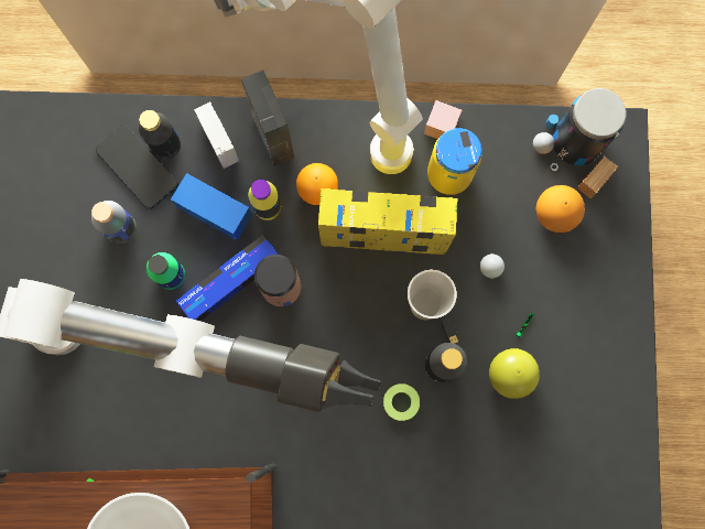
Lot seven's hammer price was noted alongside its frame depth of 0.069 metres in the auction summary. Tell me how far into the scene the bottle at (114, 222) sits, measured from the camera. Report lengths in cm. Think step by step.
Actual span ≈ 5.0 cm
Endpoints: (102, 233), (124, 210)
Apparent span = √((124 - 102)² + (233 - 210)²) = 32 px
Focal length ≈ 880 px
Distance = focal length · actual span / apparent span = 880 · 5.0 / 32 = 137.5 cm
